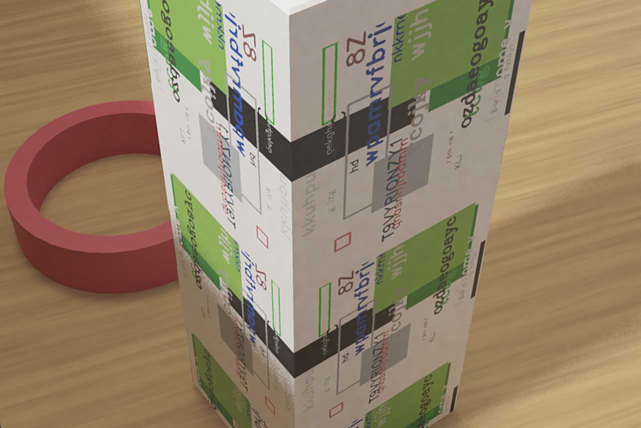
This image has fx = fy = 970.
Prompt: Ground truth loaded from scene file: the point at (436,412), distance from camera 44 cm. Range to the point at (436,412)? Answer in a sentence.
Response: The camera is 44 cm from the point at (436,412).

